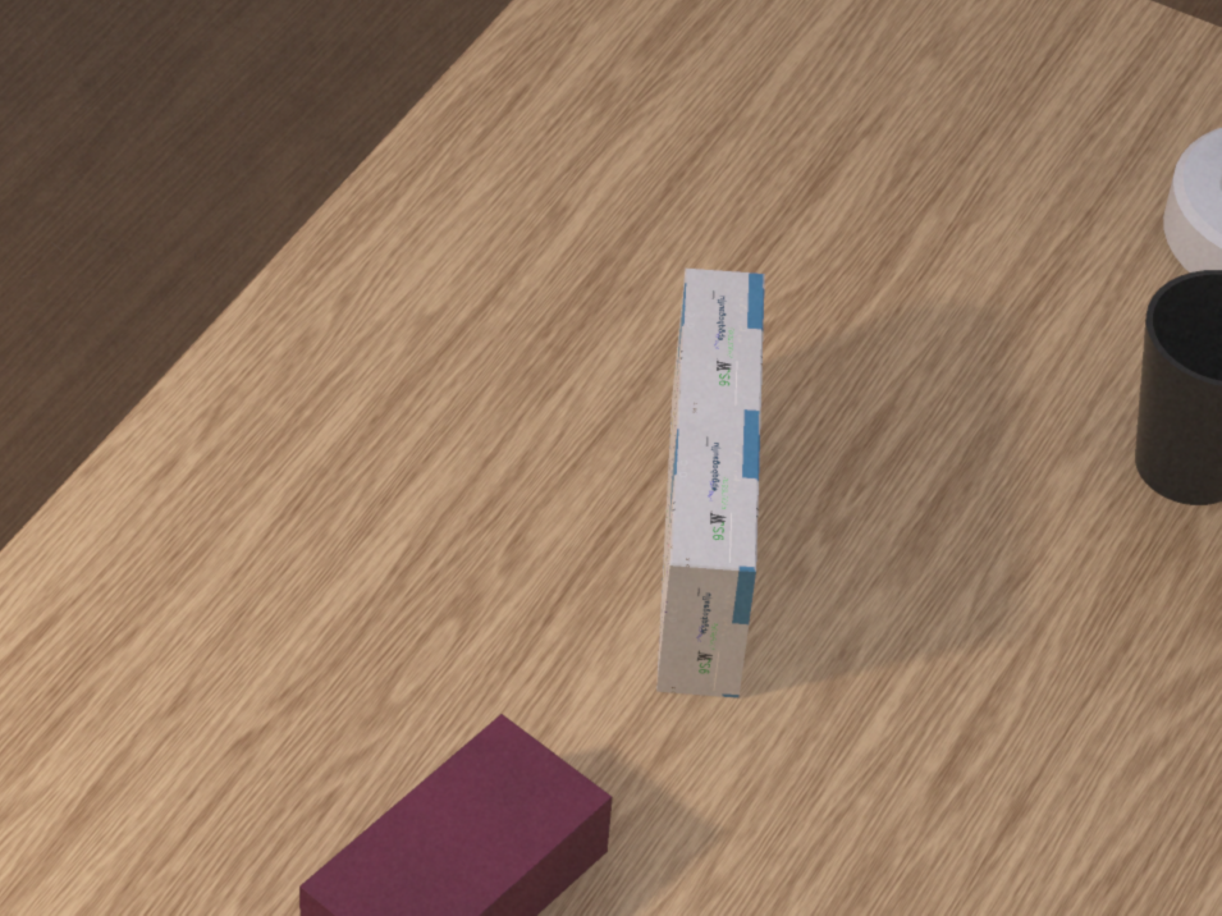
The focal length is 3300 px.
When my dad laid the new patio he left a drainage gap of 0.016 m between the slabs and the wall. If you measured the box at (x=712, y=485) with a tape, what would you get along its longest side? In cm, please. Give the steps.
Depth ~ 146.3 cm
Endpoints: (702, 693), (725, 271)
Size in the image = sqrt((725 - 702)**2 + (693 - 271)**2) = 423 px
Physical size = depth * size in the image / focal length = 146.3 * 423 / 3300 = 18.8 cm
